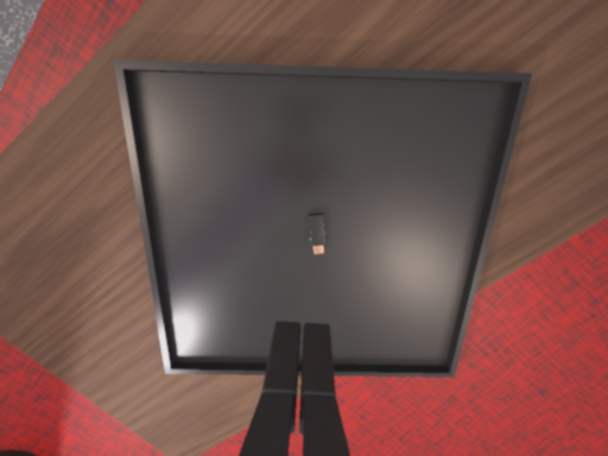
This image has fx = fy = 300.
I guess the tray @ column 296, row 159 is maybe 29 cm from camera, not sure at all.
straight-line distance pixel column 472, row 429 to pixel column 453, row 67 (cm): 35.3
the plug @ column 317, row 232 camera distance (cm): 23.3
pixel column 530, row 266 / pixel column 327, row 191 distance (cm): 18.6
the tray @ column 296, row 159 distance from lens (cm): 21.9
